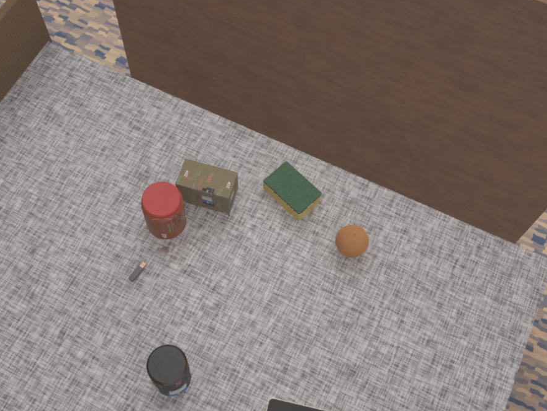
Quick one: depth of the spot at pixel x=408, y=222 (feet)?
~5 feet
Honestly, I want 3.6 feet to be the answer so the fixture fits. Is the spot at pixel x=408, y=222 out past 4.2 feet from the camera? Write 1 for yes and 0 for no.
1
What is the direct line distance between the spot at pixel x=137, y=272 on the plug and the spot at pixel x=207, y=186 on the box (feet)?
~0.7 feet
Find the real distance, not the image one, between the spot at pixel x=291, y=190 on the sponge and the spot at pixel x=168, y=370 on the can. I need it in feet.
~1.5 feet
